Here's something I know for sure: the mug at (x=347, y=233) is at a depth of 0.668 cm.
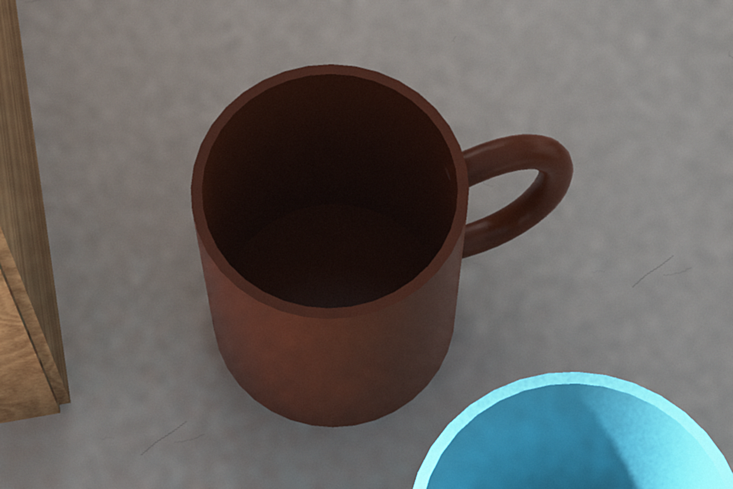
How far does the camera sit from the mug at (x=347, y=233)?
It looks closer to 0.668m, so I'd double-check that 0.668 cm.
